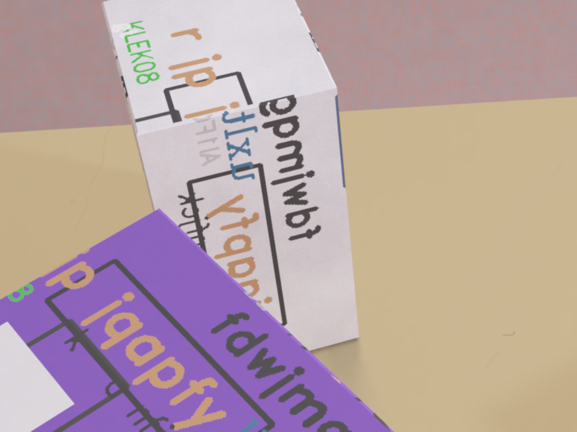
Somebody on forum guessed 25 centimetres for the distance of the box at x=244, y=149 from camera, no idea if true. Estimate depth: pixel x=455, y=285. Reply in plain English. 46.8 centimetres.
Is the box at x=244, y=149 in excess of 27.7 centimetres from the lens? Yes.
